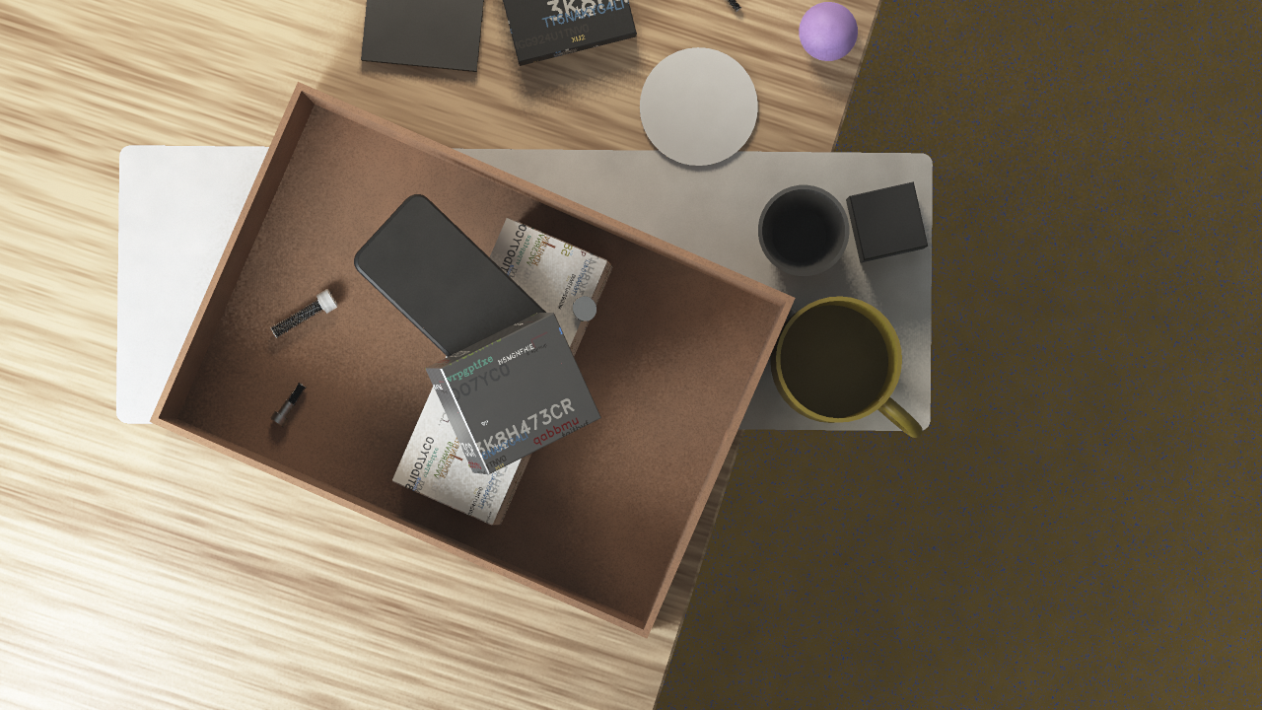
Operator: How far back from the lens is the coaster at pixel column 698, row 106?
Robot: Roughly 2.89 m.
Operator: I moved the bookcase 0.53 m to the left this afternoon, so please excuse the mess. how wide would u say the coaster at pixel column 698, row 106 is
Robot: It measures about 0.09 m.
